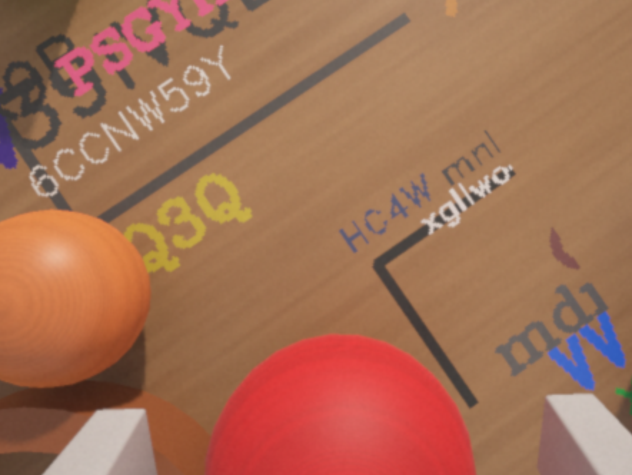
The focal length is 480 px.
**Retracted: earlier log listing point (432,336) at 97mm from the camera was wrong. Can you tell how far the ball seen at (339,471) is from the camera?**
~78mm

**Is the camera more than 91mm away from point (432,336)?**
yes

